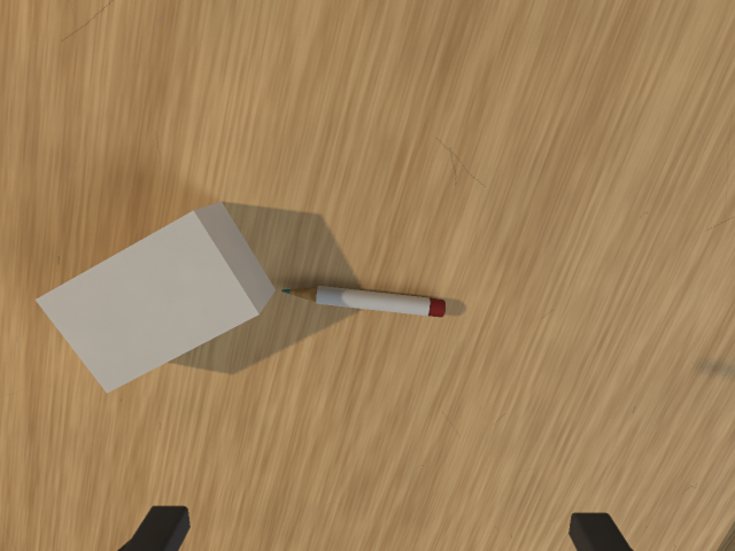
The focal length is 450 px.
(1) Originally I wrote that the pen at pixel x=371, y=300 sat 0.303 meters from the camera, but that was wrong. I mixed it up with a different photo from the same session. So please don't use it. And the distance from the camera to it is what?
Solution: Approximately 0.26 meters.
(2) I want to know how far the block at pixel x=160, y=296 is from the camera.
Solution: Roughly 0.226 meters from the viewpoint.
